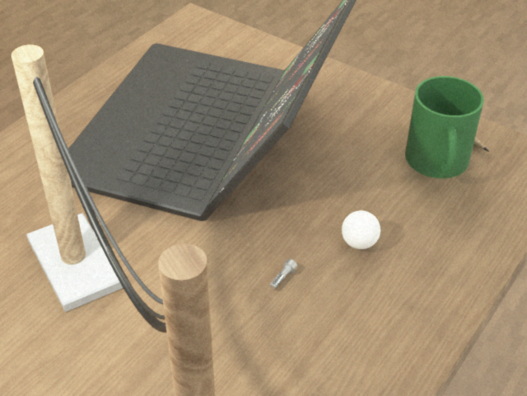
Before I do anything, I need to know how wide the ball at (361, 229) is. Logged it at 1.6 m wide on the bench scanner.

Roughly 1.6 inches. The 1.6 m figure must have the wrong number or unit.

